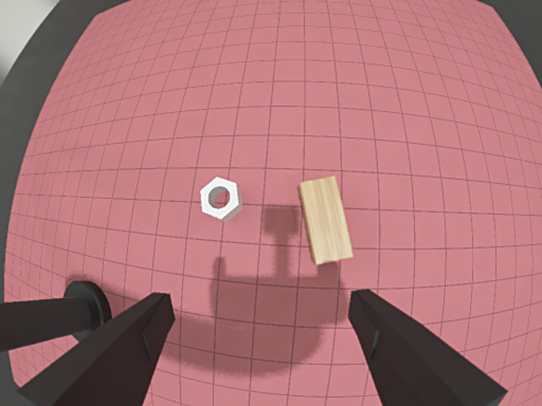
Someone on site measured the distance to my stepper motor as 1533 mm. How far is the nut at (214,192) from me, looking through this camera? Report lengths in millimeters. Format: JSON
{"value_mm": 264}

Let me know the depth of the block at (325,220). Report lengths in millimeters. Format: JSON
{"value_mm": 216}

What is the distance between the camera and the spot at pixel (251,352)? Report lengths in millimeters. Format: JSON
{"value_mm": 229}

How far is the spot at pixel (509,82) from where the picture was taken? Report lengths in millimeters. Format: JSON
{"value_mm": 264}

